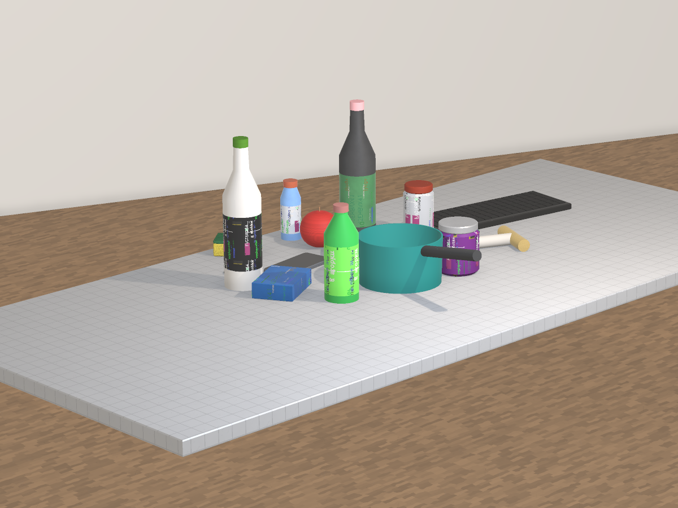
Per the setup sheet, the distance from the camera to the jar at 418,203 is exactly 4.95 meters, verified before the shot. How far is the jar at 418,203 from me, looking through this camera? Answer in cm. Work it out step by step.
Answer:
Depth ~ 495.0 cm (as stated)
Answer: 495.0 cm
